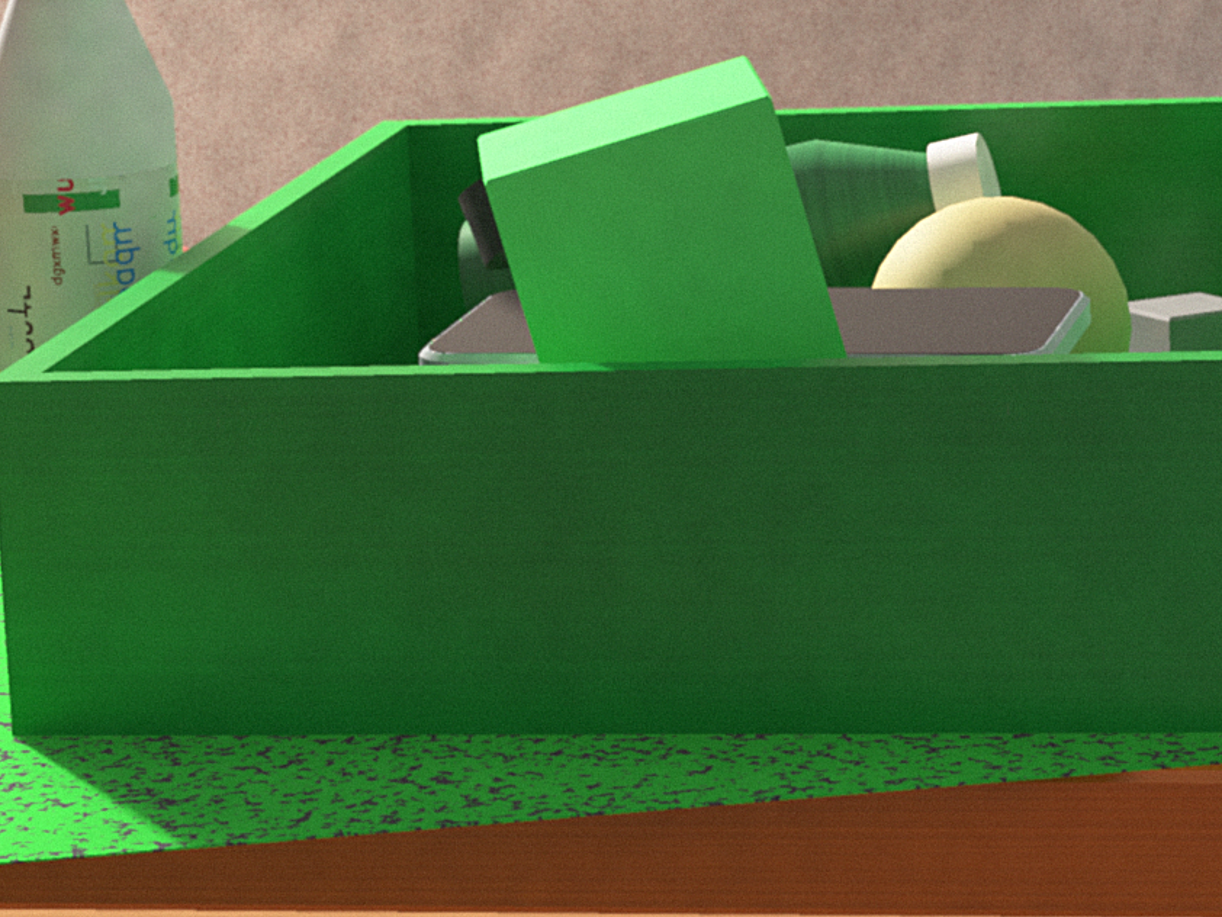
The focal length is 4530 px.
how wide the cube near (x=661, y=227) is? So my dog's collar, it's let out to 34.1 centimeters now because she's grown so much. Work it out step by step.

Distance ≈ 93.8 cm
Opposite edges: (517, 288), (802, 205)
Size in the image = √((802 − 517)² + (288 − 205)²) = 297 px
Actual size = distance × size in the image ÷ focal length = 93.8 × 297 ÷ 4530 = 6.1 cm
